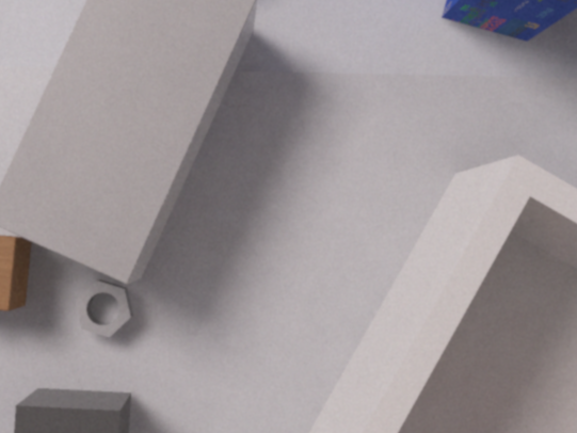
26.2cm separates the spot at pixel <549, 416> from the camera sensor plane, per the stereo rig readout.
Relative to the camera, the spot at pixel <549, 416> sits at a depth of 26.2cm.
